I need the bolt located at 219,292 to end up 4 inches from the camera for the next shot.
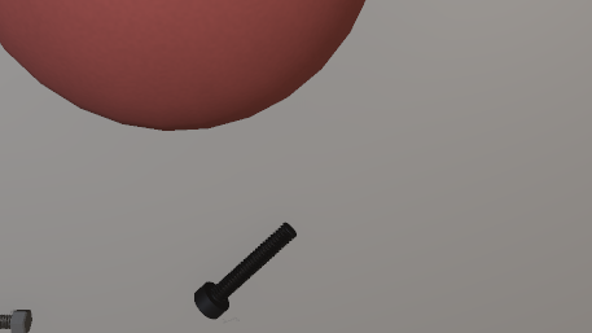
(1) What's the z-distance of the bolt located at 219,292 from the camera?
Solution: 6 inches
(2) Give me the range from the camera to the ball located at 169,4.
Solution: 2 inches
